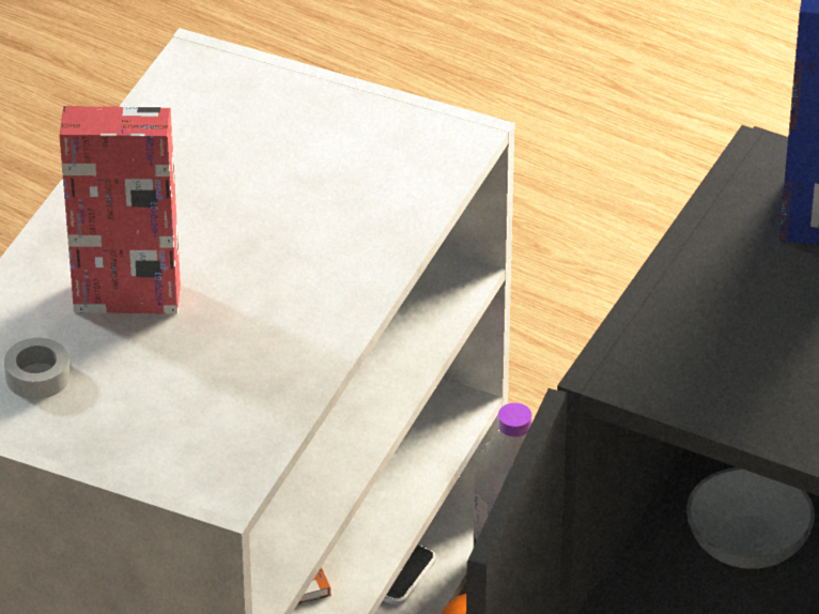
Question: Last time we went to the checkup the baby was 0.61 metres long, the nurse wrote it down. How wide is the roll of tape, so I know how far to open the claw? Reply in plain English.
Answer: In reality, the roll of tape is 0.05 metres wide.

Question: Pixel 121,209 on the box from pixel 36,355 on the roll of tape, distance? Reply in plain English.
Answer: A string stretched from pixel 121,209 on the box to pixel 36,355 on the roll of tape would measure 0.14 metres.

